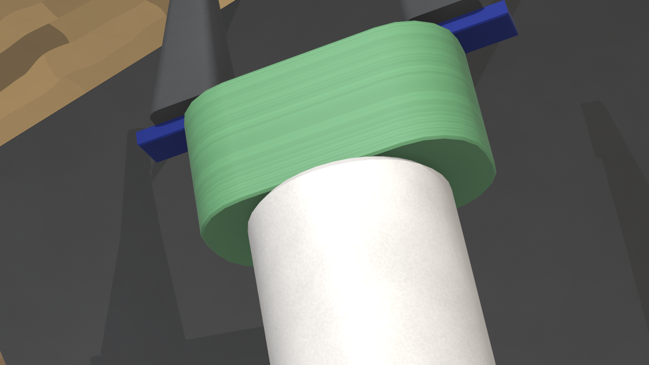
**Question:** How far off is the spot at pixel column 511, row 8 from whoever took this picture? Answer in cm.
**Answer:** roughly 80.6 cm

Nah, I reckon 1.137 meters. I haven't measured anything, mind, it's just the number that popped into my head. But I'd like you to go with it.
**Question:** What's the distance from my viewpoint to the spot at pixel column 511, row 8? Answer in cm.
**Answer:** roughly 80.6 cm

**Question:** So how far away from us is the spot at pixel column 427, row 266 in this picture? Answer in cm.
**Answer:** roughly 43.3 cm

